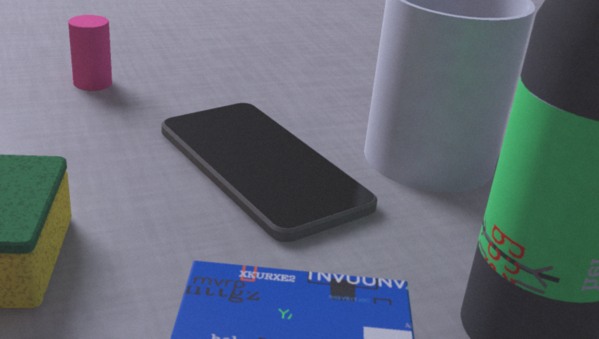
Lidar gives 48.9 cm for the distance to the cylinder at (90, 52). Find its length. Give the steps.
Depth ≈ 48.9 cm (your figure)
Opposite edges: (88, 15), (94, 90)
Span in pixels = √((94 - 88)² + (90 - 15)²) = 75 px
Focal length ≈ 720 px
Physical span = depth · span in pixels / focal length = 48.9 · 75 / 720 = 5.1 cm
